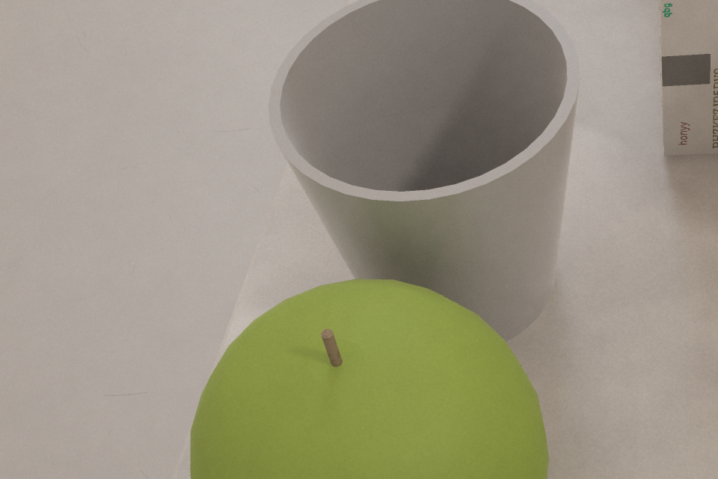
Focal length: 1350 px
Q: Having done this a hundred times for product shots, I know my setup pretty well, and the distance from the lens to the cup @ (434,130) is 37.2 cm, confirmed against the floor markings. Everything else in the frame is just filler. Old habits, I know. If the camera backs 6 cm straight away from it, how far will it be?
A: 43.2 cm.
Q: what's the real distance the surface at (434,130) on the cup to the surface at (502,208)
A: Roughly 6.9 cm.
